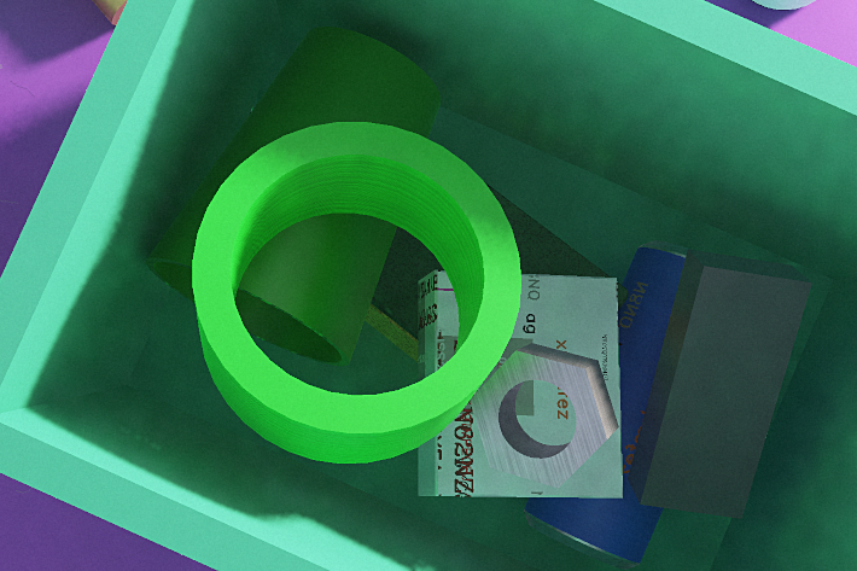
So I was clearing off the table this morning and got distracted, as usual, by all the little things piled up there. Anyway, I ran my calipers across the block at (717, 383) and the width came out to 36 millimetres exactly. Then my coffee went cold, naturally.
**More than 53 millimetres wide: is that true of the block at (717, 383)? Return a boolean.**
False

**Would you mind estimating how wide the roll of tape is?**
~77 millimetres

